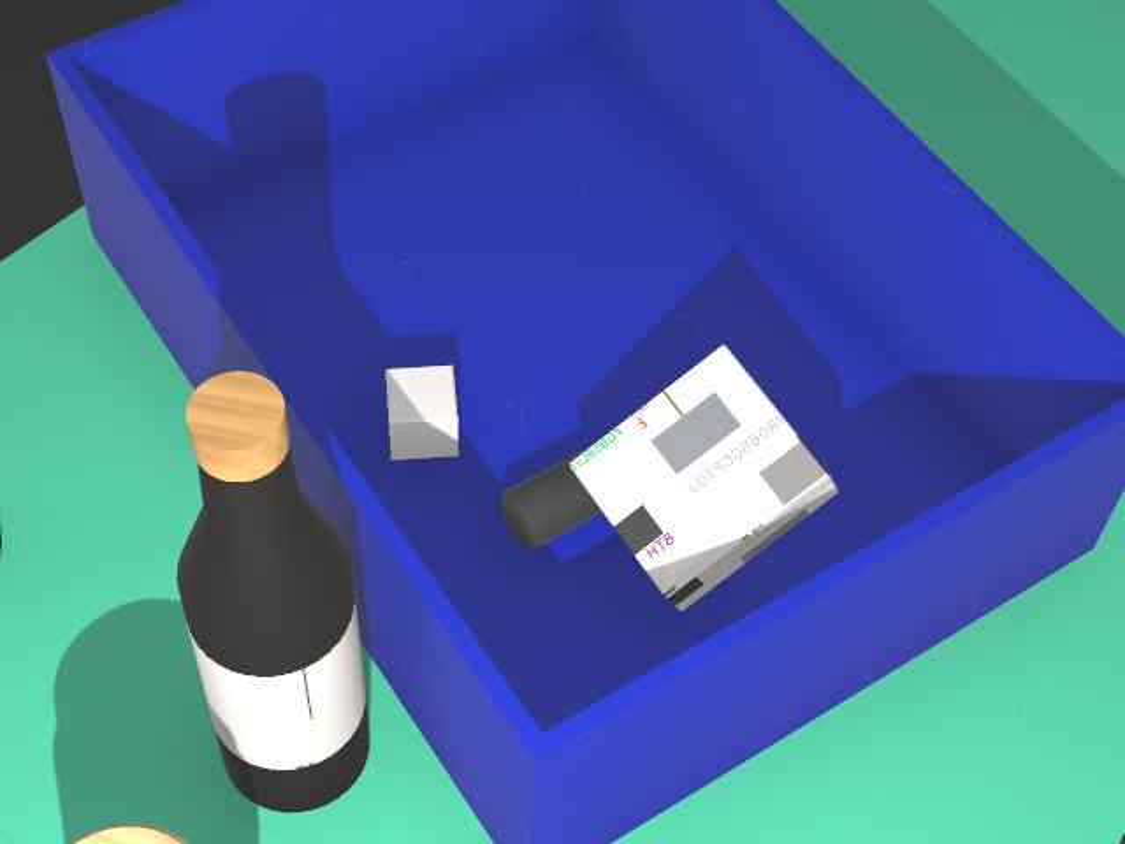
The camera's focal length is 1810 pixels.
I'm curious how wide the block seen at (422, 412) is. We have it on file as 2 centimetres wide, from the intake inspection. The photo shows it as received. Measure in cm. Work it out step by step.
Real span ≈ 2.0 cm (given)
No estimate is needed, so the answer is 2.0 cm.
